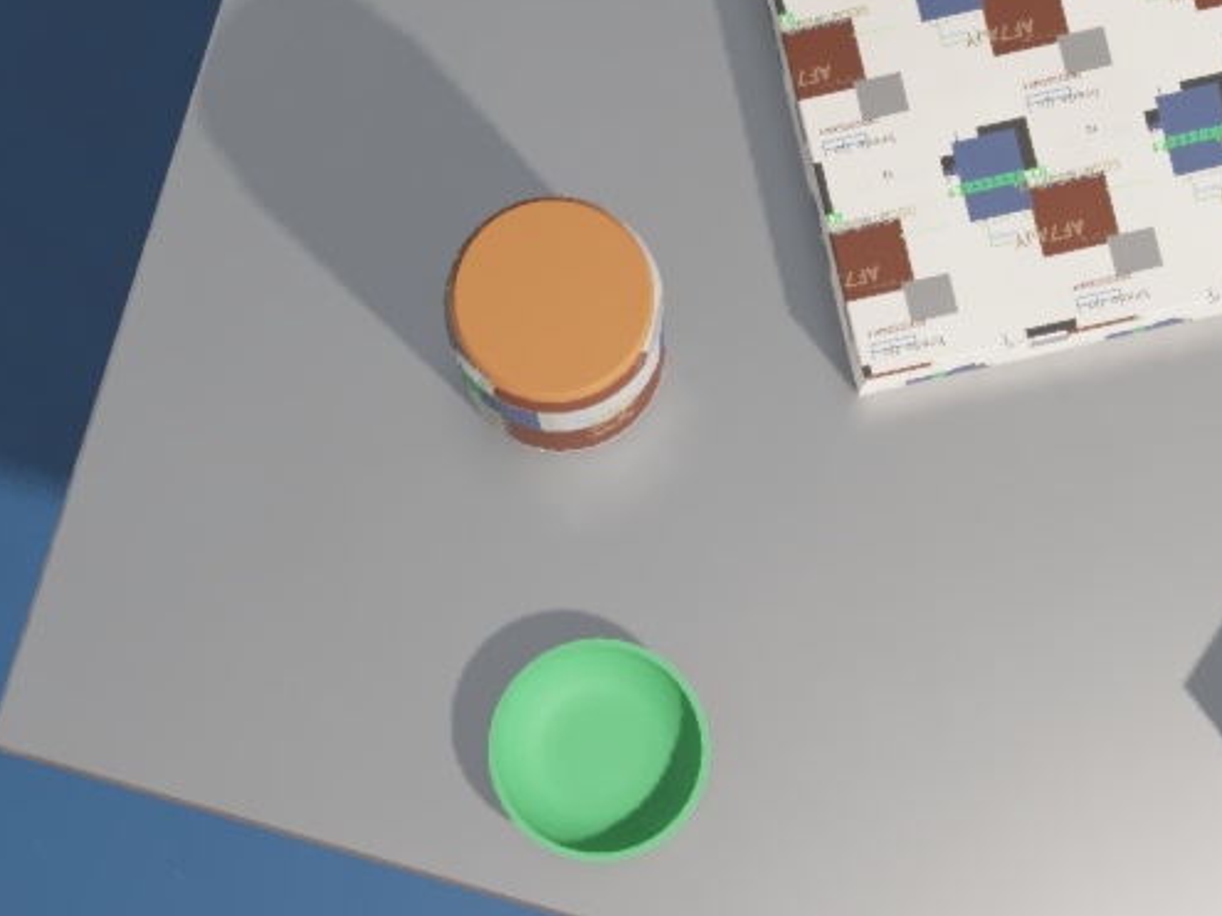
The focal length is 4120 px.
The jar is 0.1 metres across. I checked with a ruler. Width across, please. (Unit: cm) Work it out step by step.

Real span ~ 10.0 cm (as stated)
There's nothing to calculate: the width is 10.0 cm.
